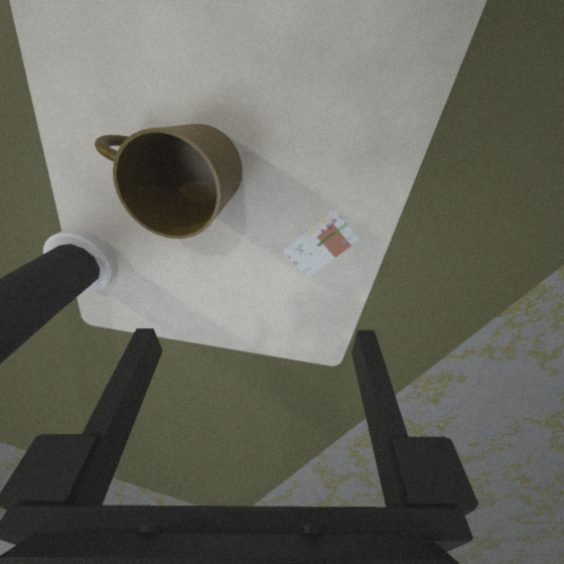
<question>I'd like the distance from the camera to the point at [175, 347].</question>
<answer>The camera is 48.7 cm from the point at [175, 347].</answer>
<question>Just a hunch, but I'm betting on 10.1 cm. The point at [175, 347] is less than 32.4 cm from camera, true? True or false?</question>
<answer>false</answer>
